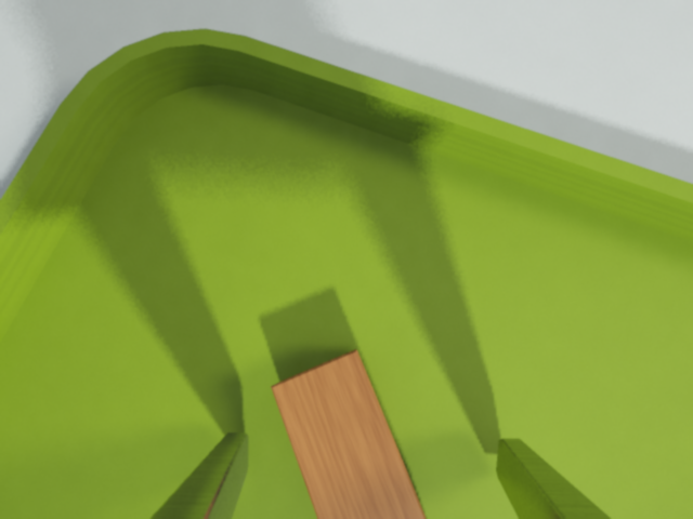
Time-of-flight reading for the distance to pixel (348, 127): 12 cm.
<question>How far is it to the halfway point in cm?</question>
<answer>6 centimetres</answer>
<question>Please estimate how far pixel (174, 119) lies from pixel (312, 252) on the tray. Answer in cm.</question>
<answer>6.3 centimetres</answer>
